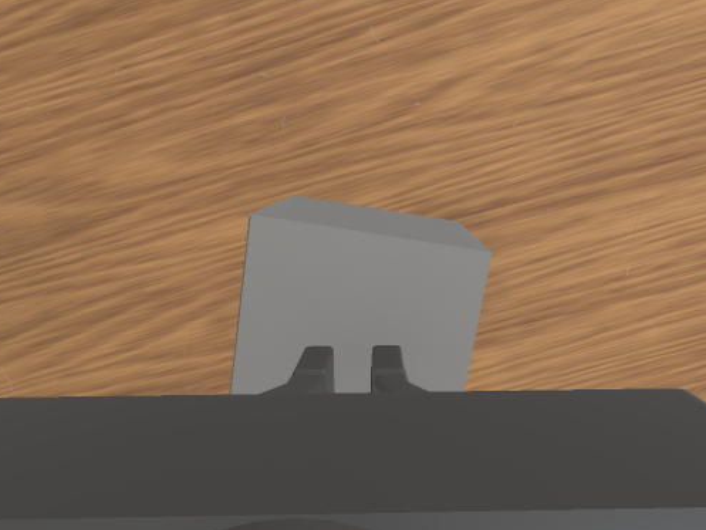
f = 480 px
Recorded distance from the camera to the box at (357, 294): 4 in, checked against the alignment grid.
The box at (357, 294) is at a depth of 4 in.
